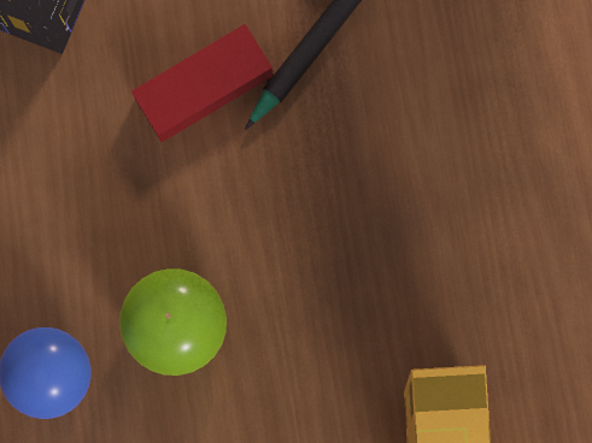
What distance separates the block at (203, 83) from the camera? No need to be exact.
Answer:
4 feet
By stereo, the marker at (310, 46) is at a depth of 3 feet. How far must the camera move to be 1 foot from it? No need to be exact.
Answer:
2 feet
